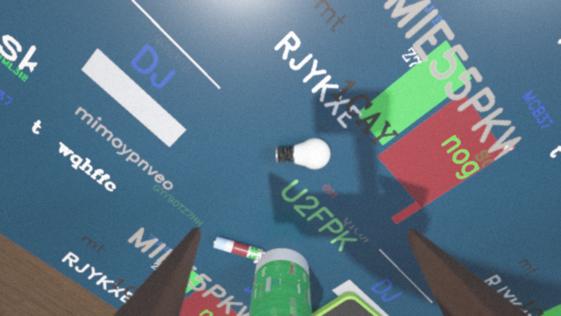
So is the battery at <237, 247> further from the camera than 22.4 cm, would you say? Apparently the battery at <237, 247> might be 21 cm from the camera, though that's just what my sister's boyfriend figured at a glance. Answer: yes
